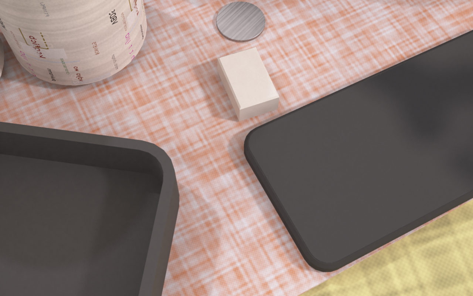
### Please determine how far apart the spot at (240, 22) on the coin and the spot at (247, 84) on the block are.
0.05 m.

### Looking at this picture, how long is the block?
0.03 m.

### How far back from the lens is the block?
0.27 m.

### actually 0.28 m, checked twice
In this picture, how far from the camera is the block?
0.28 m.

